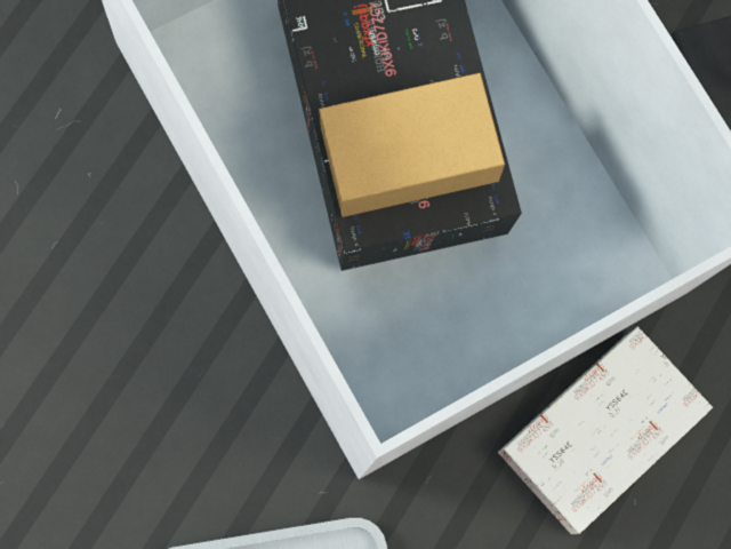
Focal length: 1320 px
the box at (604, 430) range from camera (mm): 992
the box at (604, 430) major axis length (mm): 144
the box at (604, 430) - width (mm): 83
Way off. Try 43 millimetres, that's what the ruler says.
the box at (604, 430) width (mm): 43
